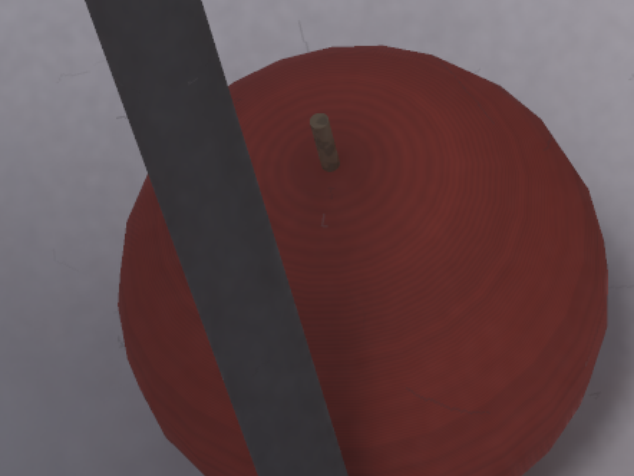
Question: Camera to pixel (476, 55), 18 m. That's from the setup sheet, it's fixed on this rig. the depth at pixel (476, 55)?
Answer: About 18 inches, going by the photo. Is 18 m a typo?

